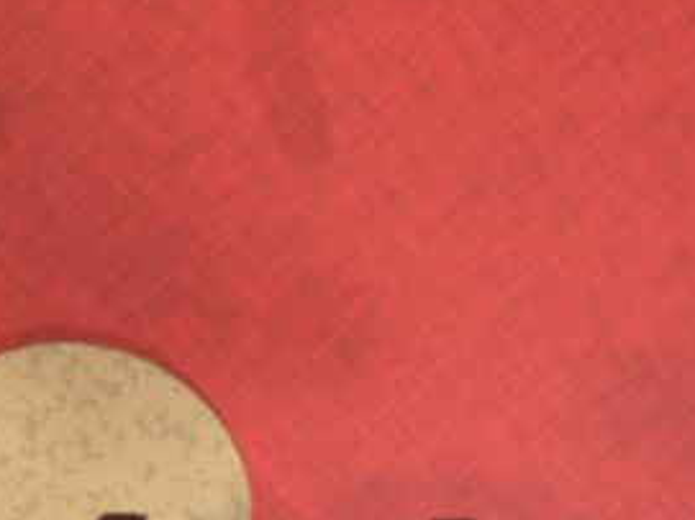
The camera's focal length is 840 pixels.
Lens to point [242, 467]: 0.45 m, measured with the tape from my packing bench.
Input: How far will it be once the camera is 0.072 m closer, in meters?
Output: 0.378 m
